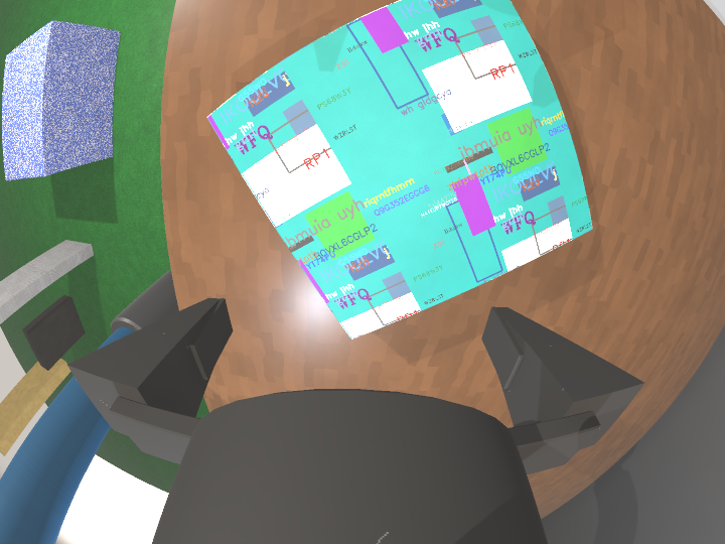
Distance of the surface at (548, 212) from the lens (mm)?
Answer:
The surface at (548, 212) sits about 181 millimeters away.
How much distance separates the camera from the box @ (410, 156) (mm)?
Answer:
Roughly 173 millimeters from the viewpoint.
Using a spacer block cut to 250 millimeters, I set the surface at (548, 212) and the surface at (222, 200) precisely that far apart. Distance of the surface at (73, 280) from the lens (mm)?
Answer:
Depth: 1193 millimeters.
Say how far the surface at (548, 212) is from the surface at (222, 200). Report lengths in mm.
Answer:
It's 250 millimeters, as stated.
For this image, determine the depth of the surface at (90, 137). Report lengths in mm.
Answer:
It's 721 millimeters away.
